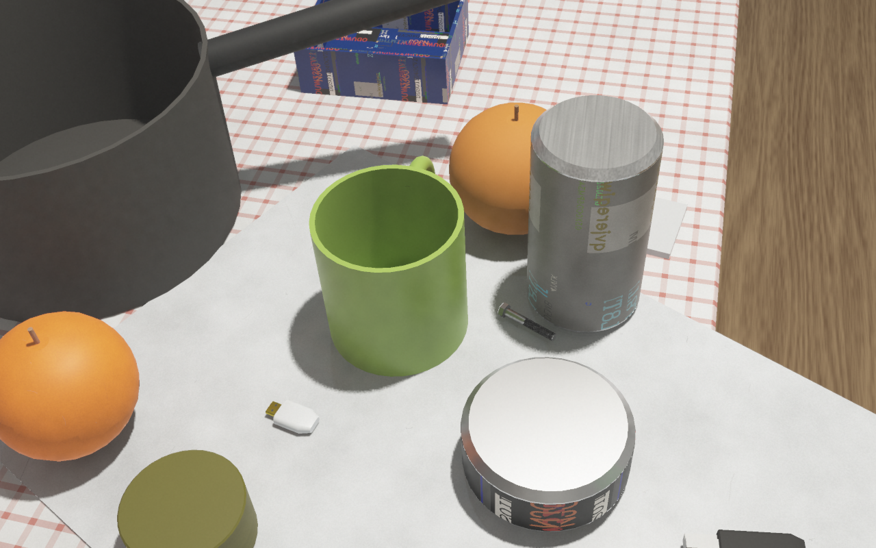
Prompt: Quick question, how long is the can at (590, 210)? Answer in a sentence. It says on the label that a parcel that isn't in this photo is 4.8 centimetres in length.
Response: The true length of the can at (590, 210), not its pixel size, is 13.2 centimetres.

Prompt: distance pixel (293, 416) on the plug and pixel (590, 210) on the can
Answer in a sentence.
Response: Measured point to point, pixel (293, 416) on the plug and pixel (590, 210) on the can are 18.9 centimetres apart.

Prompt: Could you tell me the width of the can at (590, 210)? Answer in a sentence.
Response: The width across the can at (590, 210) works out to 6.3 centimetres.

